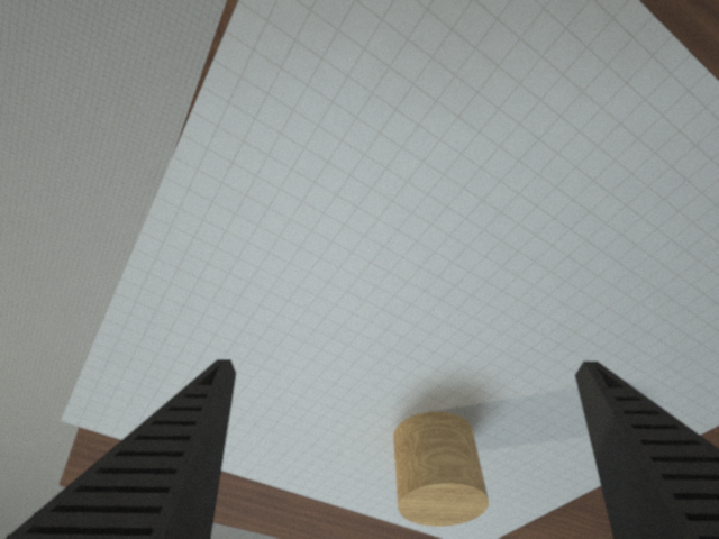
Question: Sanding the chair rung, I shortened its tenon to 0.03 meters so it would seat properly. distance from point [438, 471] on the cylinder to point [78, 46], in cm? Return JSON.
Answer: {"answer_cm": 109.5}

